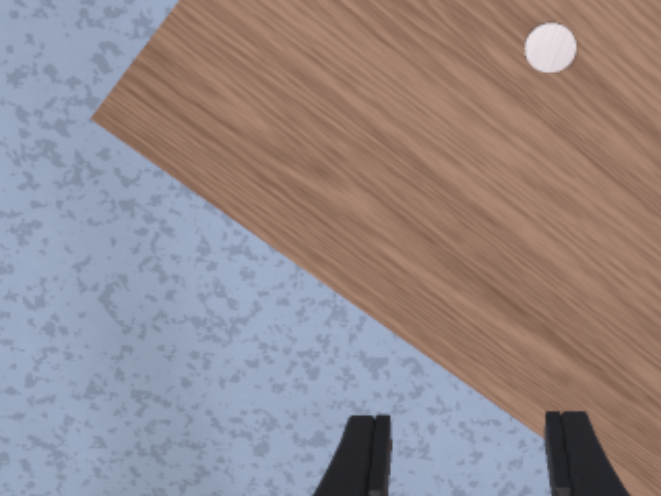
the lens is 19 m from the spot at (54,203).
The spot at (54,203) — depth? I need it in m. 19 m can't be right. It looks like about 0.412 m.
